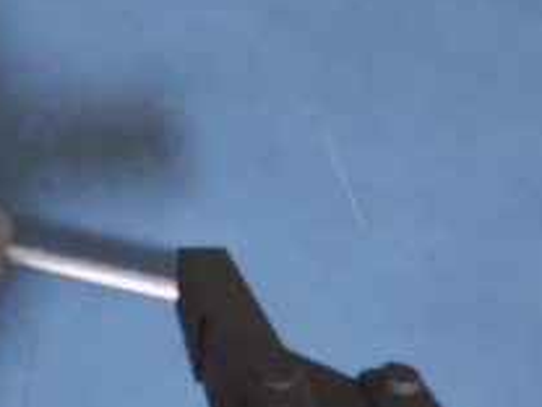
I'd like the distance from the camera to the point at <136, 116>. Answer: 0.217 meters
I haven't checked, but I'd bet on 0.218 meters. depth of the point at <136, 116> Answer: 0.217 meters
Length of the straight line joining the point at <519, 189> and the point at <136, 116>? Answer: 0.107 meters
